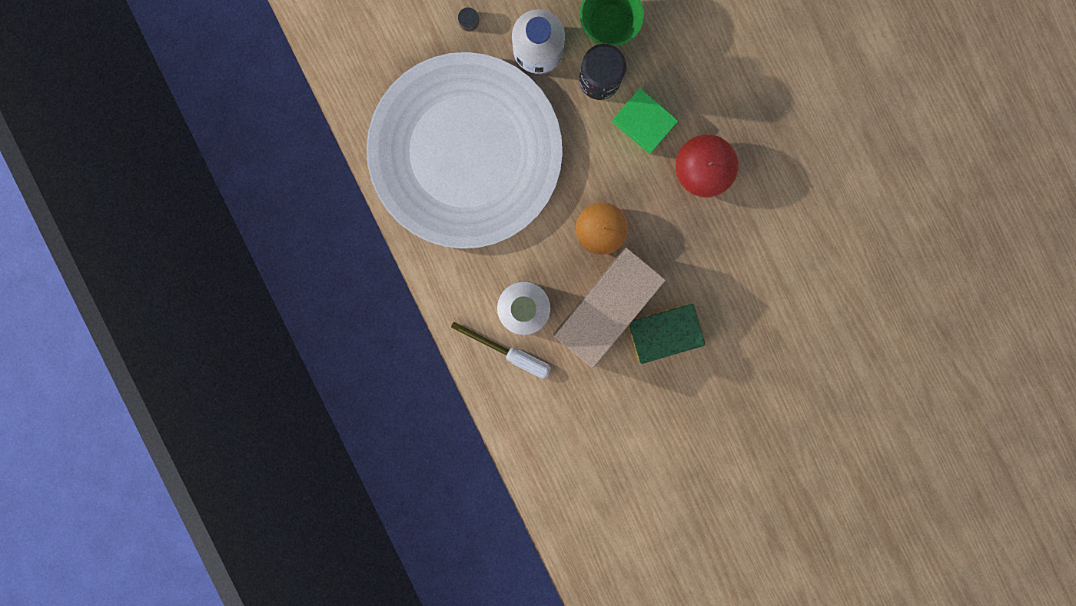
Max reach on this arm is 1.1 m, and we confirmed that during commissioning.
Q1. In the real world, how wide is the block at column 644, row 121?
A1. around 0.06 m

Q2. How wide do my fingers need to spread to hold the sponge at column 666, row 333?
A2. around 0.06 m

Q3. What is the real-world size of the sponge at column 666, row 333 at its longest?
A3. around 0.09 m

